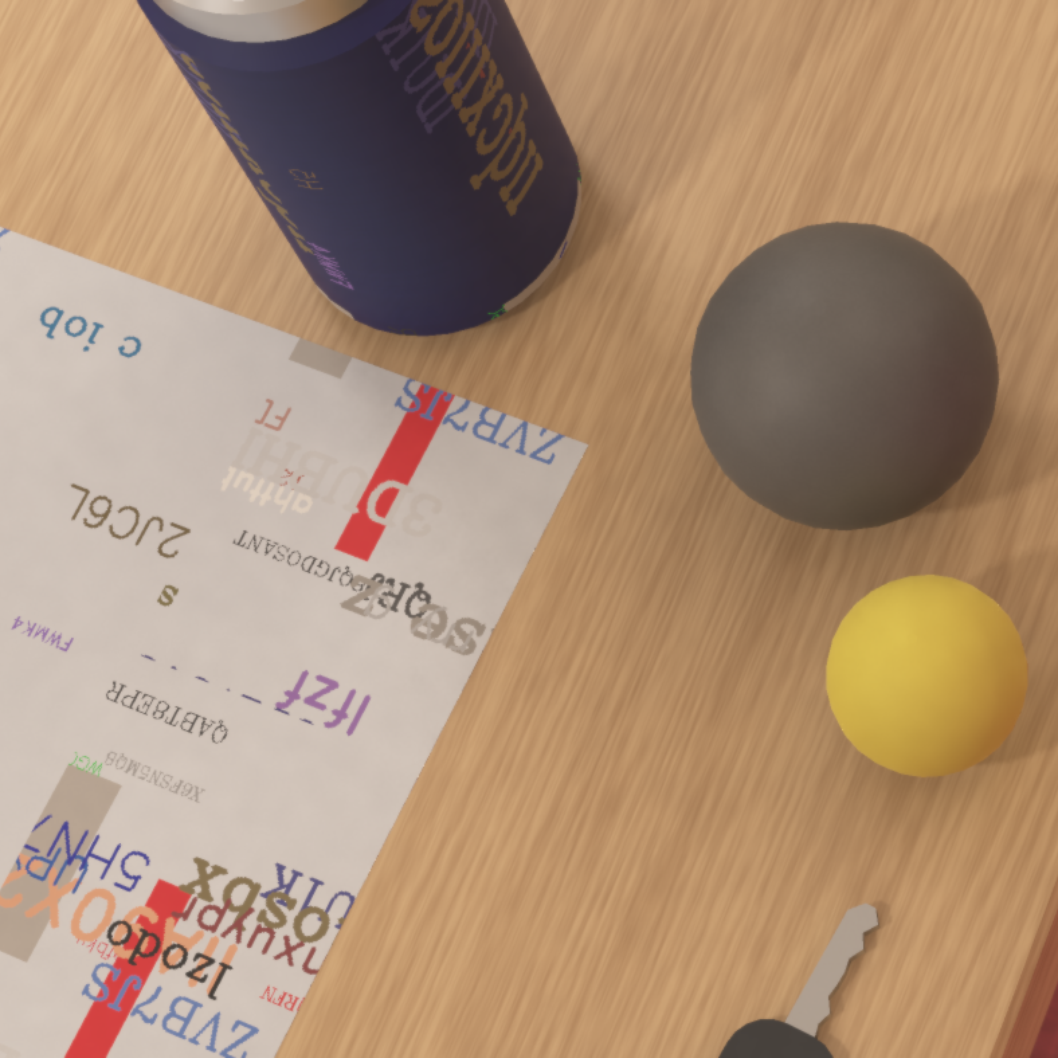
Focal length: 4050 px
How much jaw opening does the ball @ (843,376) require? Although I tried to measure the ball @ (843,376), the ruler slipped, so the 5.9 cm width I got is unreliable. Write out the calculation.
Distance ≈ 86.3 cm
Opposite edges: (735, 484), (953, 267)
Size in the image = √((953 - 735)² + (484 - 267)²) = 308 px
Real size = distance × size in the image / focal length = 86.3 × 308 / 4050 = 6.6 cm
